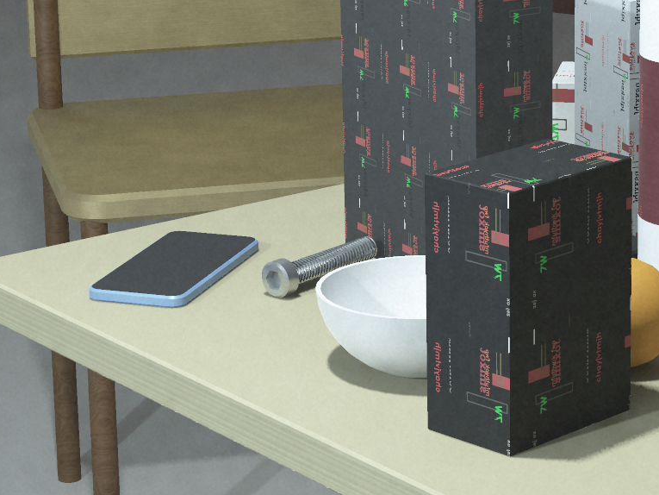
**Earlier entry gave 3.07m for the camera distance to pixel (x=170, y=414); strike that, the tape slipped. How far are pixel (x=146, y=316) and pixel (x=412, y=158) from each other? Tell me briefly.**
Somewhere around 0.21m.

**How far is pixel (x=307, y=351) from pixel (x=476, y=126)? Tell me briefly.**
Just about 0.18m.

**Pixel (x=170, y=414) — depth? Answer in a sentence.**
The camera is 3.53m from pixel (x=170, y=414).

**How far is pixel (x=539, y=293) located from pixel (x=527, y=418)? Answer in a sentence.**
My estimate is 0.07m.

